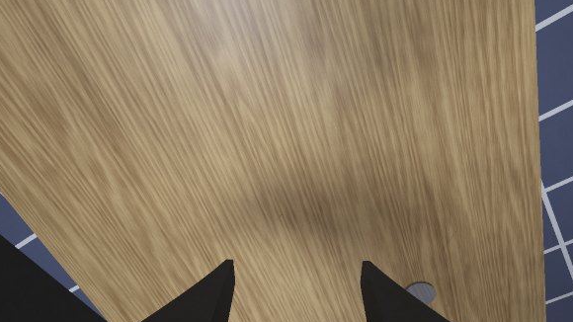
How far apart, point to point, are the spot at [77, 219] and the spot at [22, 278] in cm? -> around 43.4 cm
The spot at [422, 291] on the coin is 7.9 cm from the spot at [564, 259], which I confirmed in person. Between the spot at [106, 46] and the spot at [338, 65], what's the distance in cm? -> around 9.8 cm
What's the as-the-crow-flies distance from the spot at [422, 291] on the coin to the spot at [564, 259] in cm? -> 7.9 cm
